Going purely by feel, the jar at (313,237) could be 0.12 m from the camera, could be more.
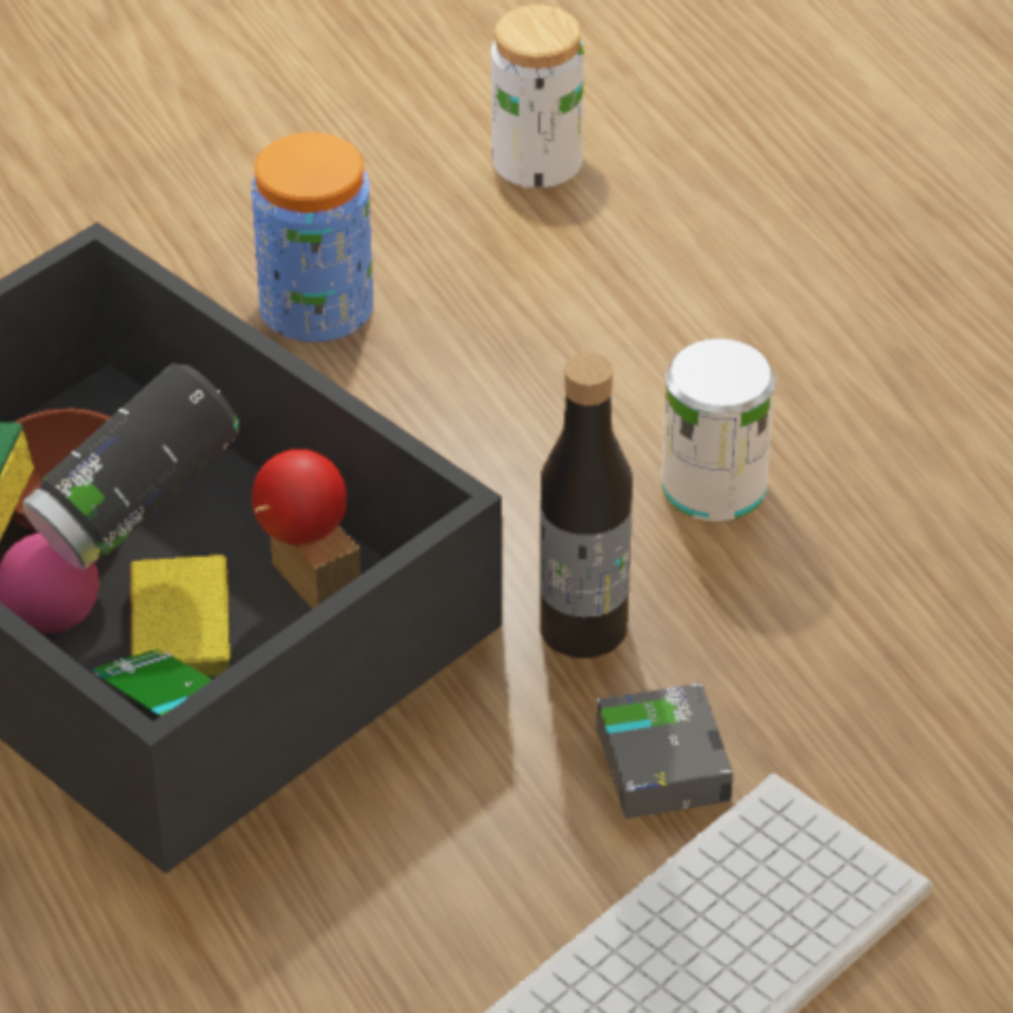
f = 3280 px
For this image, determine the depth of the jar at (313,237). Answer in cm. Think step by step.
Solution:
Physical size ≈ 15.1 cm
Opposite edges: (308, 133), (316, 340)
Size in pixels = √((316 - 308)² + (340 - 133)²) = 207 px
Distance from the camera = focal length · physical size / size in pixels = 3280 · 15.1 / 207 = 239.3 cm
